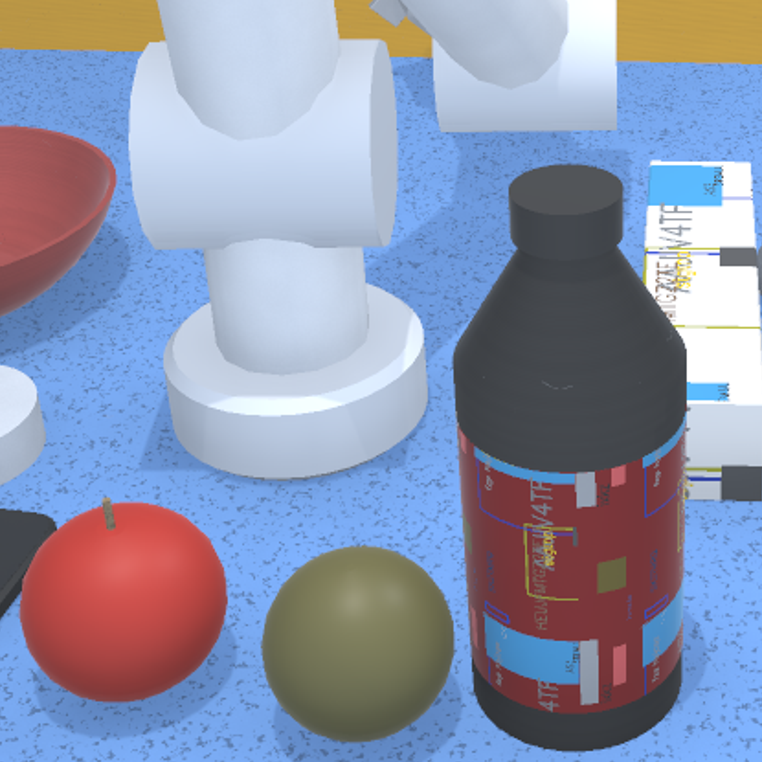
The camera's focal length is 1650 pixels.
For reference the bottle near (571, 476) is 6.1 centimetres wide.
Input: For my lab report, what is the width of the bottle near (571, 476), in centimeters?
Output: 6.1 cm.
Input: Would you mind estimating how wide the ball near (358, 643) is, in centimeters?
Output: 5.3 cm.
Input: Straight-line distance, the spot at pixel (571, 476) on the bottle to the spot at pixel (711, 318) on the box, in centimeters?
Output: 18.8 cm.
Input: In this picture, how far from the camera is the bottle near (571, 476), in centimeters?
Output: 43.1 cm.
